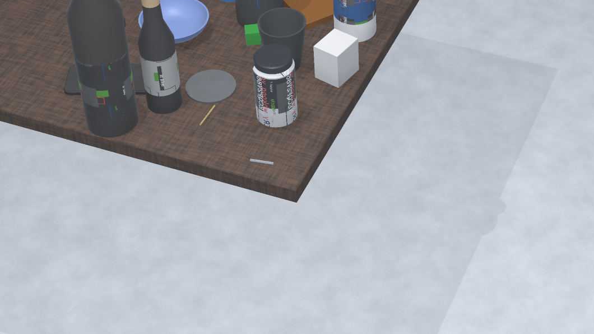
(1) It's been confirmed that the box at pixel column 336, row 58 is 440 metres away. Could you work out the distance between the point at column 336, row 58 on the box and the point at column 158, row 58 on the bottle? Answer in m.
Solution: My estimate is 0.3 metres.
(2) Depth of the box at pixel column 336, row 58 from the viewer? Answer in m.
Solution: About 2.43 metres, going by the photo. Is 440 metres a typo?
